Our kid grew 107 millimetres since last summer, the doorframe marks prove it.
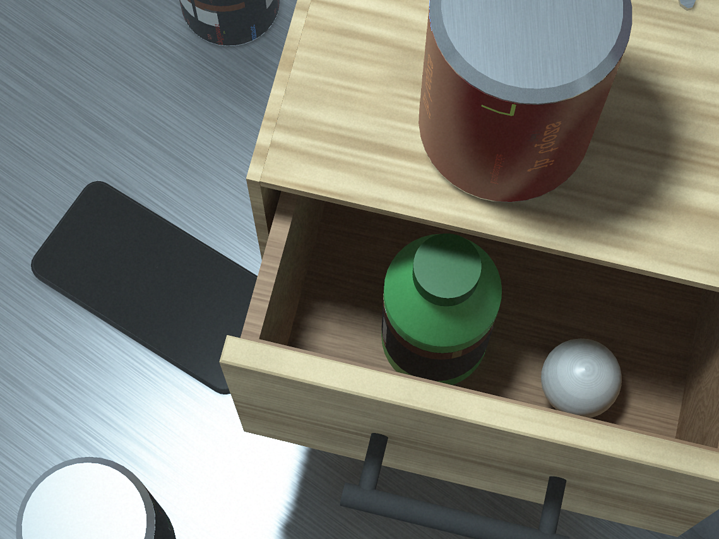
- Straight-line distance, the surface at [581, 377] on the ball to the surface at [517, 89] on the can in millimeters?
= 233
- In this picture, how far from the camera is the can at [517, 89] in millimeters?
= 539
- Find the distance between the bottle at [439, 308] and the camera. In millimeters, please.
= 679
